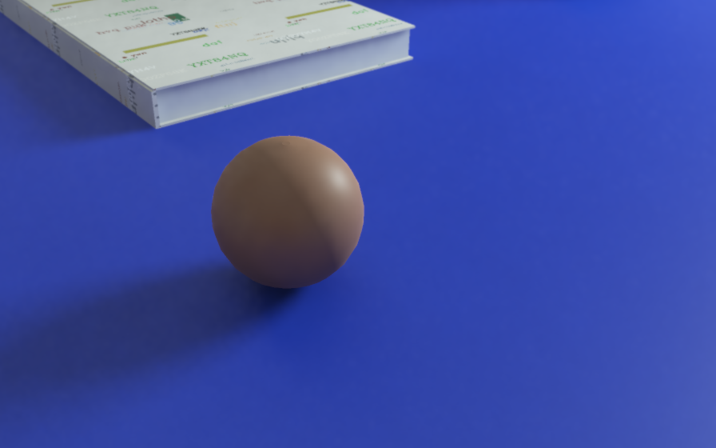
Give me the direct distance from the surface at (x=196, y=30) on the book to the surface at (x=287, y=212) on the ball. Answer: approximately 20.1 centimeters
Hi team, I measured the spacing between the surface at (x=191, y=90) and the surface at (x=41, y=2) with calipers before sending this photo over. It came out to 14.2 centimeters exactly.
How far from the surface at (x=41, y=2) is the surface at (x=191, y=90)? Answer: 14.2 centimeters
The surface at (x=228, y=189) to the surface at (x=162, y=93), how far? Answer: approximately 12.5 centimeters
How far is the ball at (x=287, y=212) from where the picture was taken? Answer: approximately 19.6 centimeters
